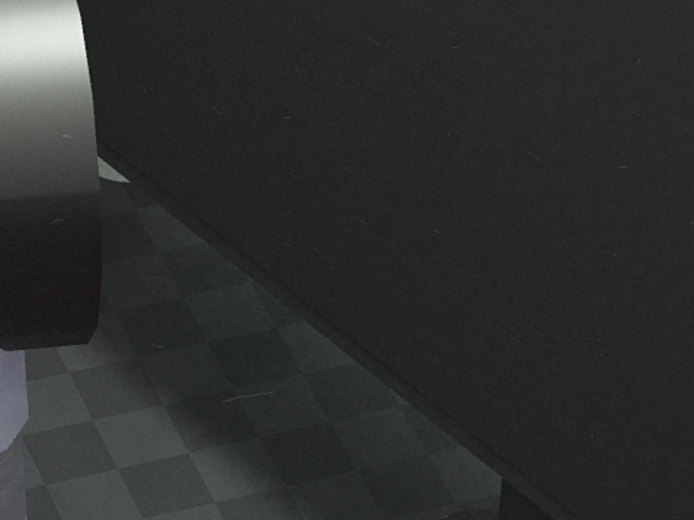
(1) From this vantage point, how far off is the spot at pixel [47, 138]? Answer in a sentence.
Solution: The spot at pixel [47, 138] has a depth from the camera of 97.9 cm.
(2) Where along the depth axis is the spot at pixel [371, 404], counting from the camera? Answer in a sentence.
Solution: The camera sees the spot at pixel [371, 404] at a depth of 184.8 cm.
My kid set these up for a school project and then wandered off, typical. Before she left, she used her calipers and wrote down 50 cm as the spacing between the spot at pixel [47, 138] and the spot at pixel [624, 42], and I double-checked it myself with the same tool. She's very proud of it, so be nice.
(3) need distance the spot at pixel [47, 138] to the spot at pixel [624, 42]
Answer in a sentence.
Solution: The 3D distance between the spot at pixel [47, 138] and the spot at pixel [624, 42] comes to 50 cm.
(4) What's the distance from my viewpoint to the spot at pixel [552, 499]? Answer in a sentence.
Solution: Seen from the camera, the spot at pixel [552, 499] lies at a depth of 159.7 cm.
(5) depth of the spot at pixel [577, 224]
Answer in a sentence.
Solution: Measured from the camera, the spot at pixel [577, 224] is 151.3 cm away.
